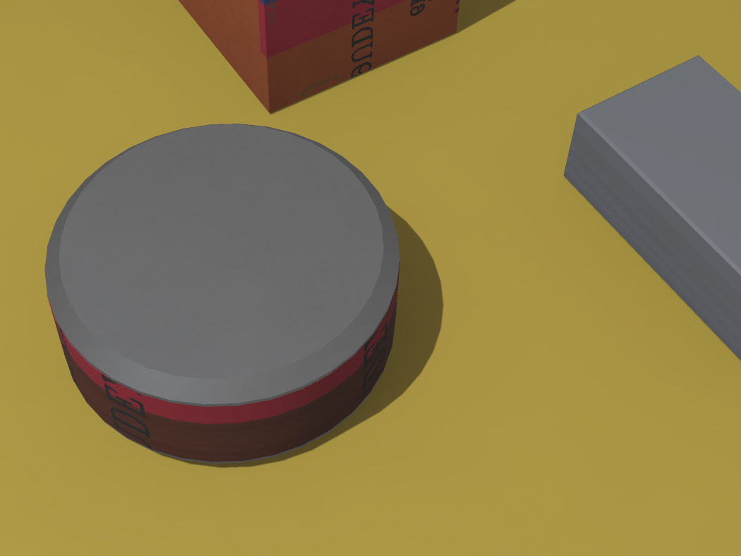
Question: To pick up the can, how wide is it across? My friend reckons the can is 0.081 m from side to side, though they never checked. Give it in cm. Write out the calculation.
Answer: Distance ≈ 30.2 cm
Opposite edges: (48, 300), (397, 286)
Apparent size = √((397 − 48)² + (300 − 286)²) = 349 px
Focal length ≈ 1290 px
True size = distance × apparent size / focal length = 30.2 × 349 / 1290 = 8.2 cm
